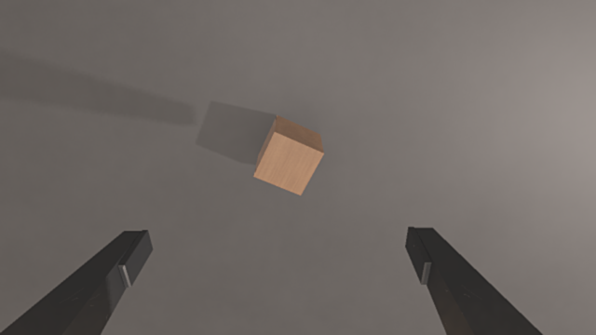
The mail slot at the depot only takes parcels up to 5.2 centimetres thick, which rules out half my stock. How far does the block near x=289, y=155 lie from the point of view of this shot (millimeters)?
The depth is 176mm.
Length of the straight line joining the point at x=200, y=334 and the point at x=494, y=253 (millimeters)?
Somewhere around 232mm.
